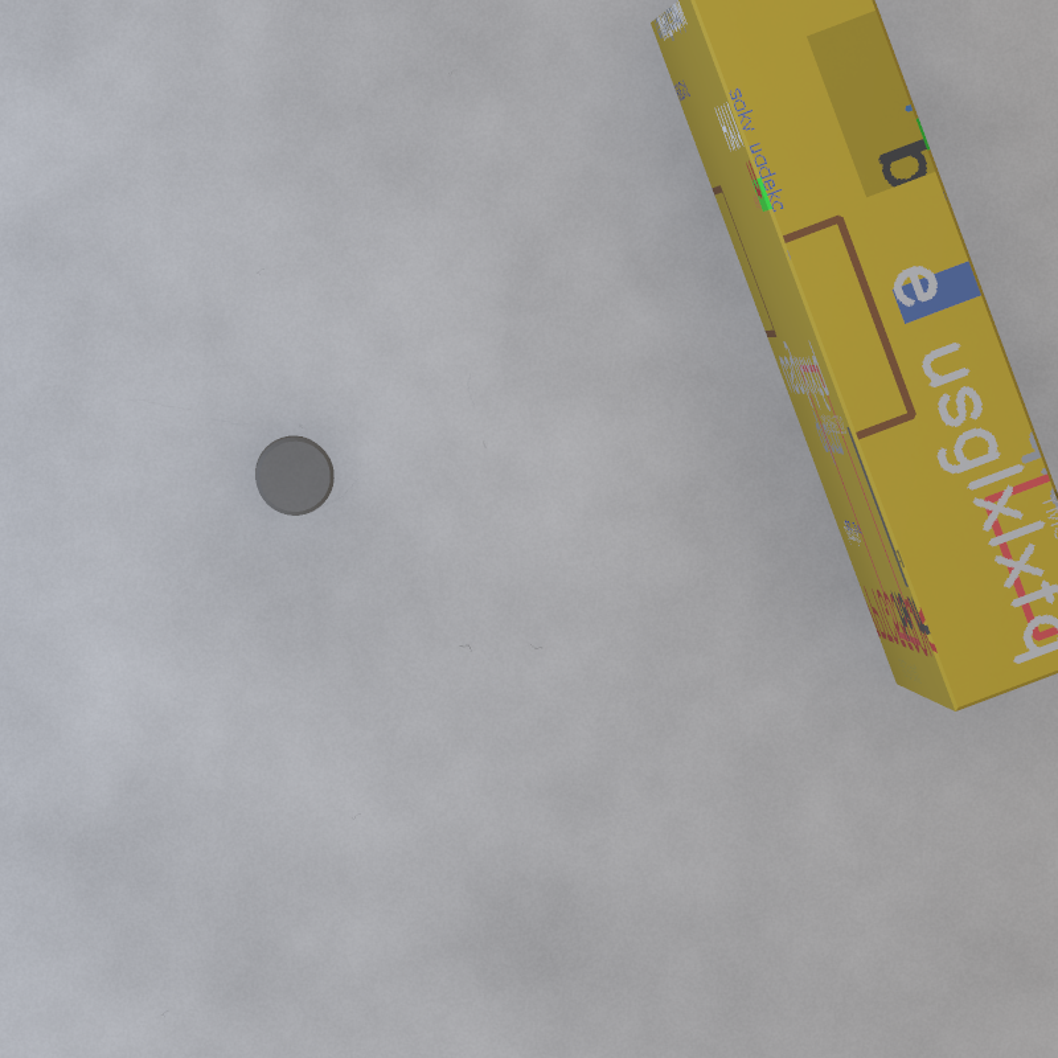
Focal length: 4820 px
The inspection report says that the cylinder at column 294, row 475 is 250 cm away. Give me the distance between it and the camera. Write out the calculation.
Depth = 250.0 cm (given)
Answer: 250.0 cm
